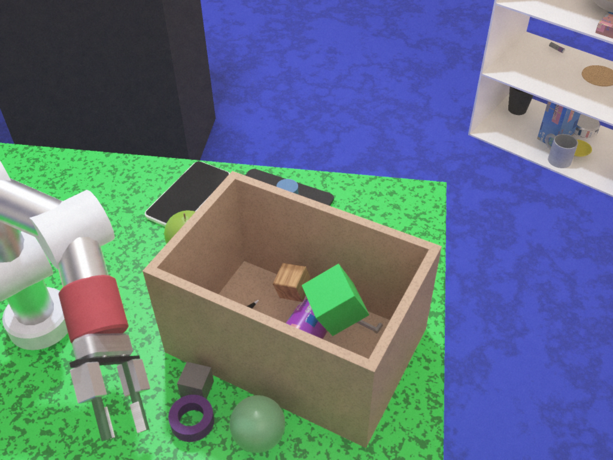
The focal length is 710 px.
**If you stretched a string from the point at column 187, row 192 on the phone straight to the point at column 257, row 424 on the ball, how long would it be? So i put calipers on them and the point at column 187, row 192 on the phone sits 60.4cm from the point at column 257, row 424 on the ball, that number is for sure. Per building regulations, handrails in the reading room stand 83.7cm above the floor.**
60.4cm.

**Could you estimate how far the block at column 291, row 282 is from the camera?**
About 119.3cm.

